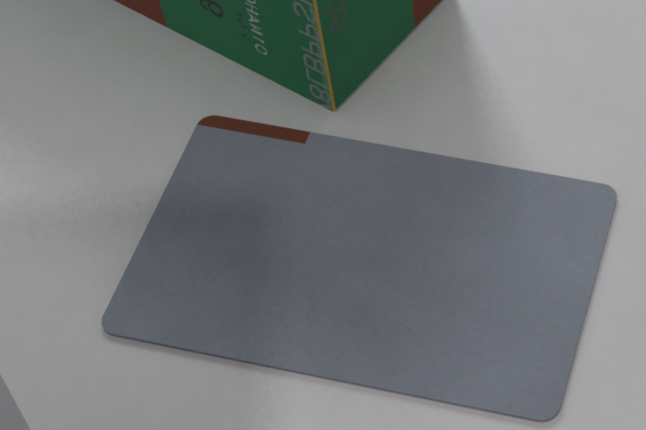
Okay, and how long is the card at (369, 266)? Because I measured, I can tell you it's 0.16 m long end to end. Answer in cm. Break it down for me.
True size = 16.0 cm (given)
No estimate is needed, so the answer is 16.0 cm.
